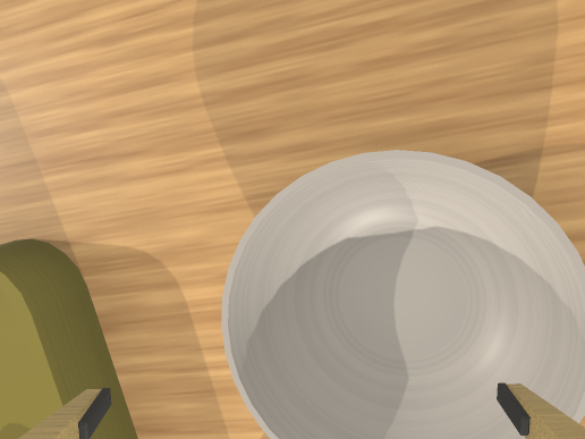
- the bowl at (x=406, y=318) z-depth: 252 mm
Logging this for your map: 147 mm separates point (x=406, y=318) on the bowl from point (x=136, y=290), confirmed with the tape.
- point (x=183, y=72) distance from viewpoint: 263 mm
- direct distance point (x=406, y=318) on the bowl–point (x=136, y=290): 147 mm
